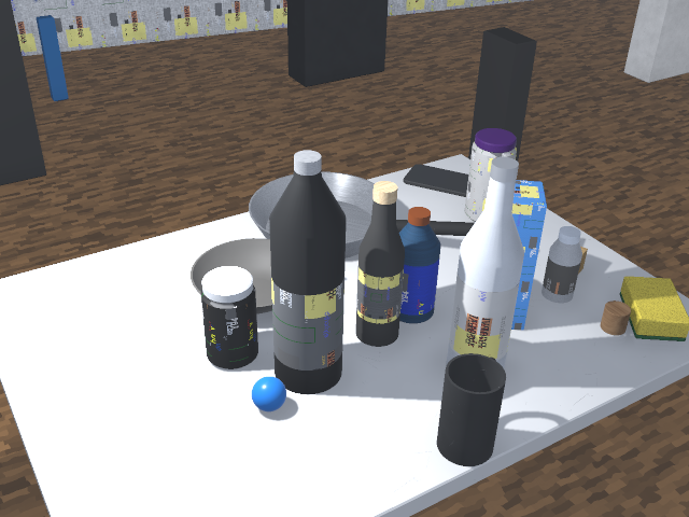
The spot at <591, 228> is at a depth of 256.3cm.
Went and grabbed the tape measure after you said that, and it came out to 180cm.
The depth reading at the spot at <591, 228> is 180cm.
